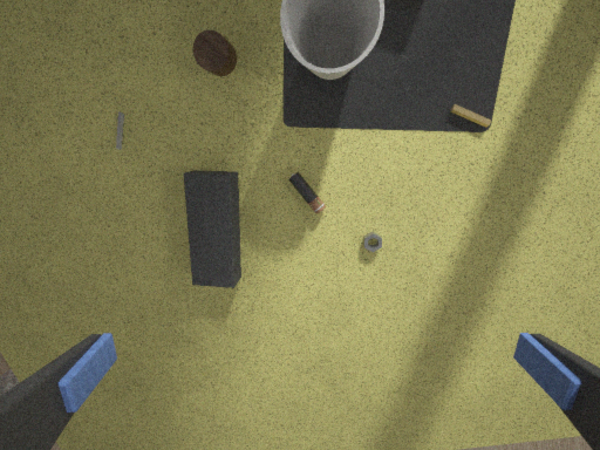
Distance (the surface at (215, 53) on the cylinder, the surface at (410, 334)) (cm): 38.6
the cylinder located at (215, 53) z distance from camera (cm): 28.7
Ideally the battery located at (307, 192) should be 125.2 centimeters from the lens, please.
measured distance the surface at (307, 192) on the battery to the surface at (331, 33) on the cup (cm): 15.7
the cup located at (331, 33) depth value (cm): 29.3
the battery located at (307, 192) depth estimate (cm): 32.9
